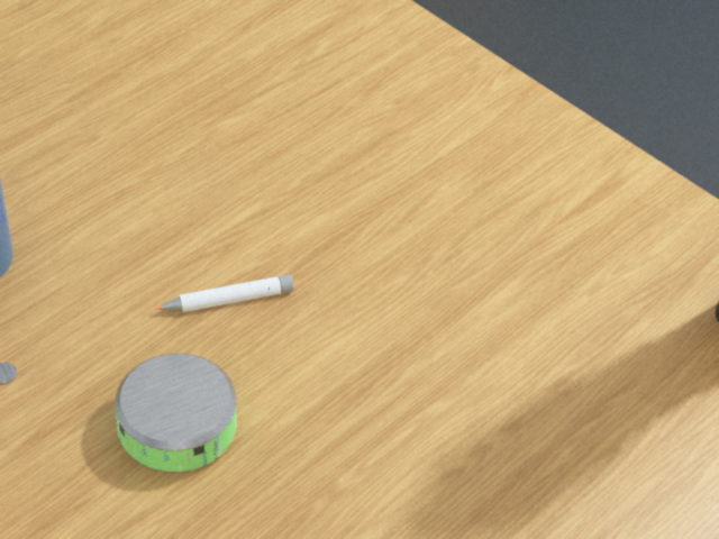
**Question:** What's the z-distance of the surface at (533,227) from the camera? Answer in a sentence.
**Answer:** The camera is separated from the surface at (533,227) by 1.21 meters.

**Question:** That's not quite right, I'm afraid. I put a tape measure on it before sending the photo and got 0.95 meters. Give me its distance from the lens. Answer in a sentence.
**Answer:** The distance from the camera to the surface at (533,227) is 0.95 meters.

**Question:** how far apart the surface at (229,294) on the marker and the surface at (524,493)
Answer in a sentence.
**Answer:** Measured point to point, the surface at (229,294) on the marker and the surface at (524,493) are 0.213 meters apart.

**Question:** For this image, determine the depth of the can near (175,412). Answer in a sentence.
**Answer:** Measured from the camera, the can near (175,412) is 0.801 meters away.

